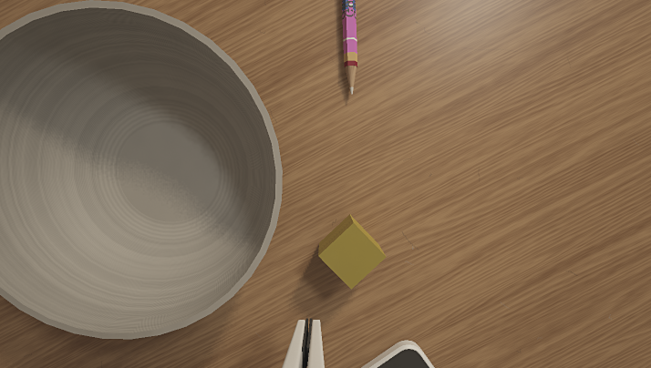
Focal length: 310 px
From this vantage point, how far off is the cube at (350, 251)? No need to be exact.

Roughly 0.17 m from the viewpoint.

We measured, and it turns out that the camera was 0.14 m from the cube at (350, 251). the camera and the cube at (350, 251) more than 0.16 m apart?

no

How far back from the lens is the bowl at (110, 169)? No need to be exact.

The depth is 0.16 m.

